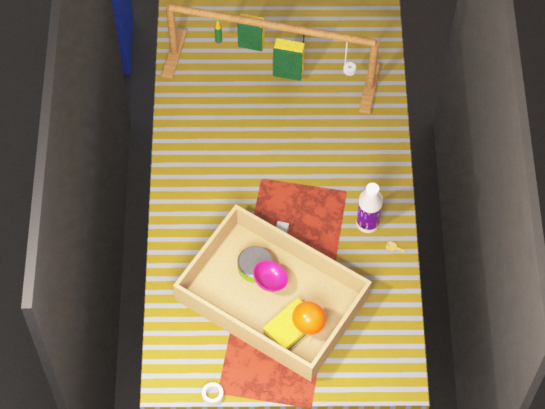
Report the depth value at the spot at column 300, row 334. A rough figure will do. ~298 cm
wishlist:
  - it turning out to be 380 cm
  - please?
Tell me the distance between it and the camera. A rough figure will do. ~298 cm
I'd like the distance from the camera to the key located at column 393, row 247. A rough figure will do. ~313 cm
